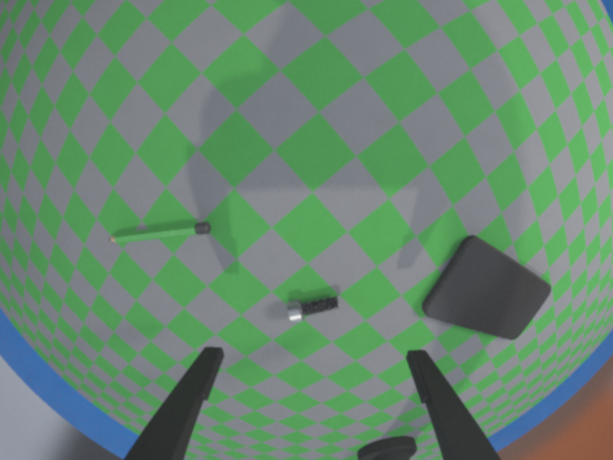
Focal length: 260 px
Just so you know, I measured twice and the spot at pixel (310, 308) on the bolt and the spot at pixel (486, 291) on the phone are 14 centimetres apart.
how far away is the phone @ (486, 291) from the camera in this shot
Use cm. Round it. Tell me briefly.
The depth is 17 centimetres.

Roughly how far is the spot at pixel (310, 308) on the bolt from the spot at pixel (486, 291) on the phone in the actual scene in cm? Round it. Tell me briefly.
The stated value is 14 centimetres.

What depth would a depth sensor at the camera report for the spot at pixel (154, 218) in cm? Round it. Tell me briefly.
Depth: 16 centimetres.

